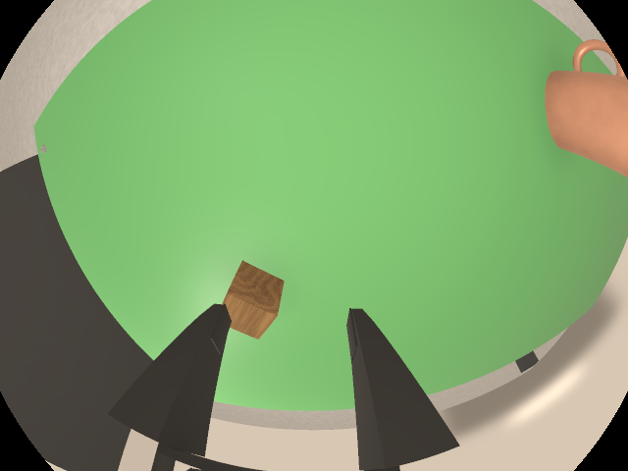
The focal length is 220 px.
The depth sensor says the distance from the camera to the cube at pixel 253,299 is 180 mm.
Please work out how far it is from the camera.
180 mm.

